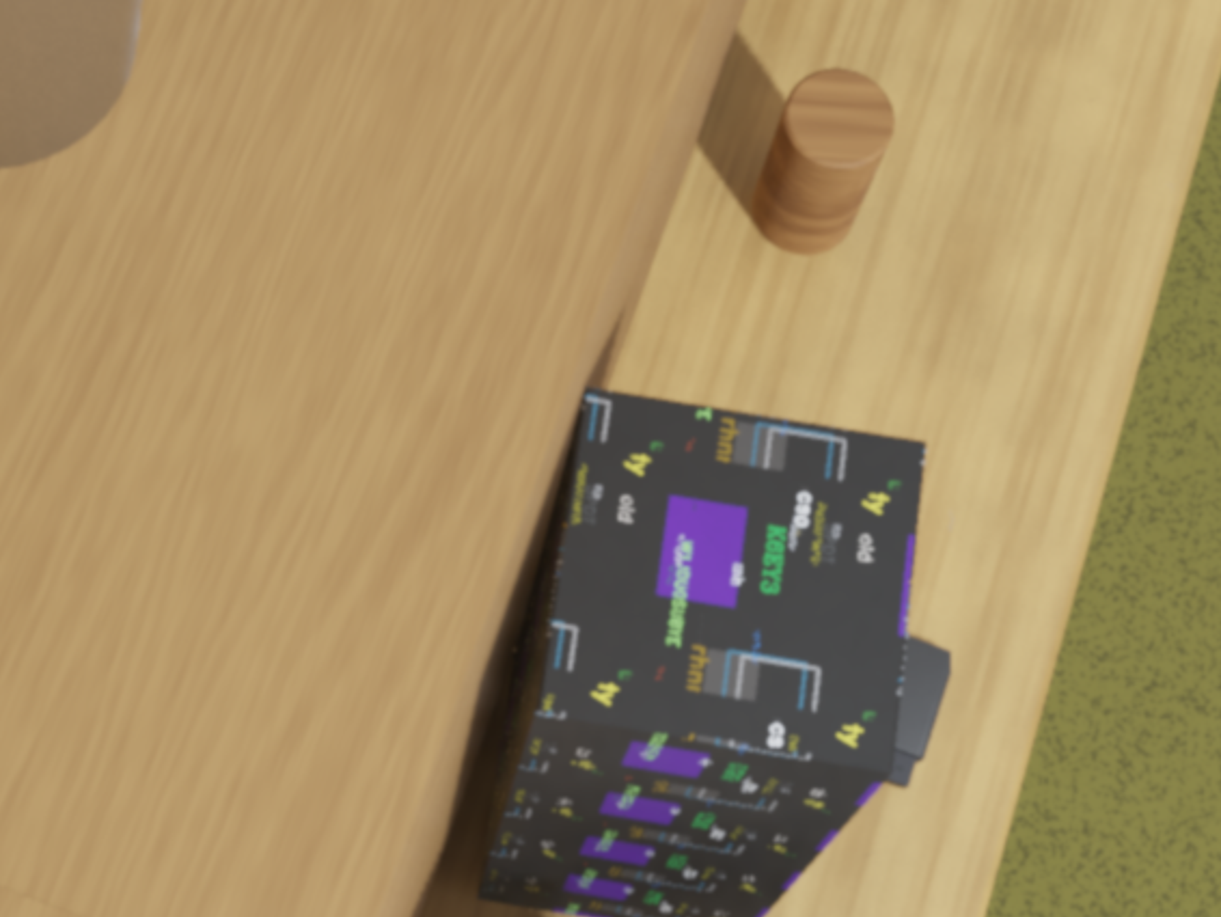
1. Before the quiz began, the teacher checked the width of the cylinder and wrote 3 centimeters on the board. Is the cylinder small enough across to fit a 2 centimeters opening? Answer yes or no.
no
